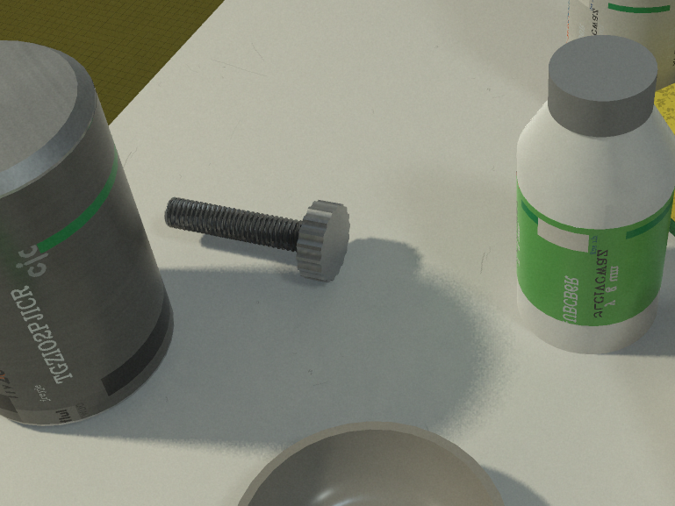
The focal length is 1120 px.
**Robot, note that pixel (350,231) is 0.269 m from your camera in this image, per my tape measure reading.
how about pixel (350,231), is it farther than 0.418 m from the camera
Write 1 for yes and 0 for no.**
0

